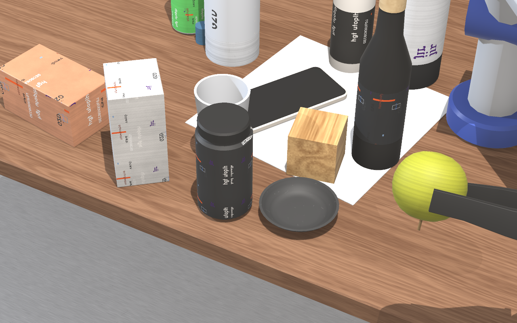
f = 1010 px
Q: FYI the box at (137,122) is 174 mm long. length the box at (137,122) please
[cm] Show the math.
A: Physical size = 17.4 cm, as given
There's nothing to calculate: the length is 17.4 cm.
